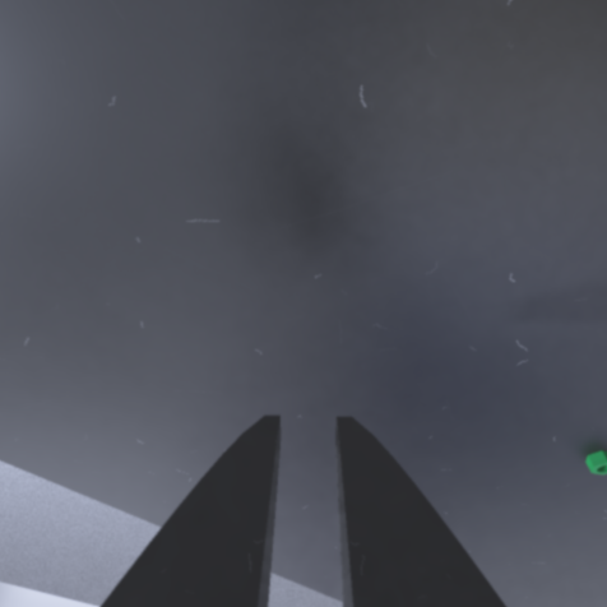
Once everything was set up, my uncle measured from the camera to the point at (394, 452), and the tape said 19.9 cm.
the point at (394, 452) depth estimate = 19.9 cm.
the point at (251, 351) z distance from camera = 15.1 cm.
